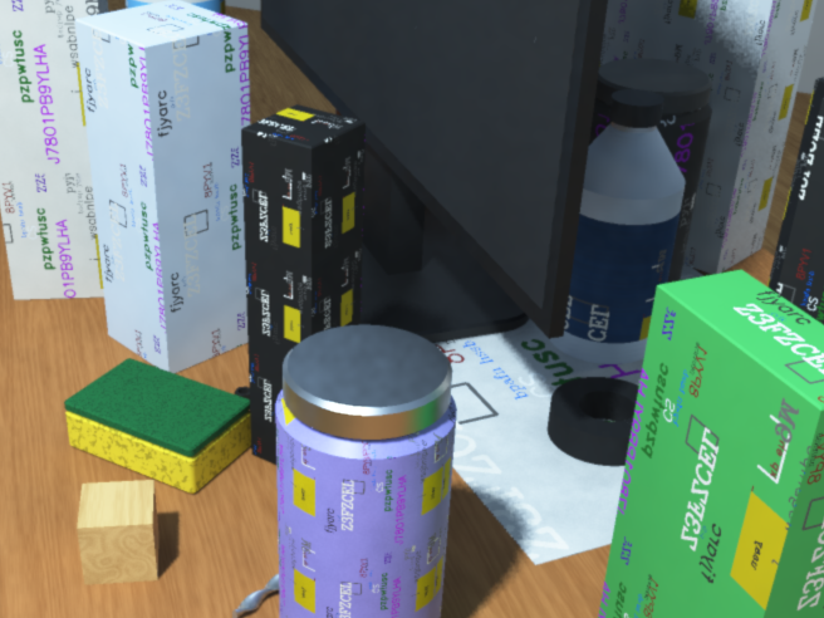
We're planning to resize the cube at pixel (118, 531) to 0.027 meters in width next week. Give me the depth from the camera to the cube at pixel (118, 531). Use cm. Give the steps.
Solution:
Physical size ≈ 3.7 cm
Edges: (78, 534), (157, 529)
Apparent size = √((157 − 78)² + (534 − 529)²) = 79 px
Focal length ≈ 1200 px
Distance = focal length × physical size ÷ apparent size = 1200 × 3.7 ÷ 79 = 56.2 cm
